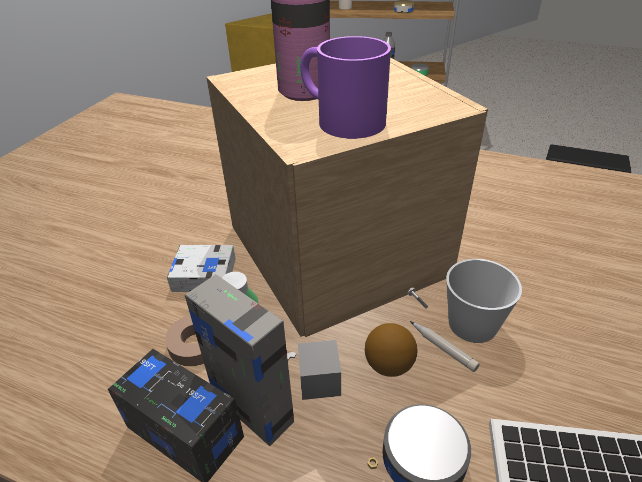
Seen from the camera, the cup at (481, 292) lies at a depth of 25 in.
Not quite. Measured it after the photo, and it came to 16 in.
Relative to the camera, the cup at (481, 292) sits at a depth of 16 in.
